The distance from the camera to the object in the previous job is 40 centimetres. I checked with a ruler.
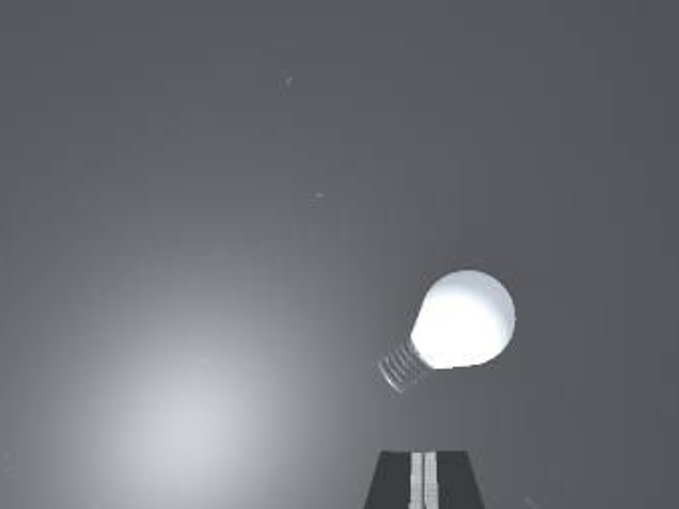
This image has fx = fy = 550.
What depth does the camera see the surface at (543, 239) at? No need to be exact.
Approx. 21 centimetres
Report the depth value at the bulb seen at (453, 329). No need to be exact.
Approx. 19 centimetres
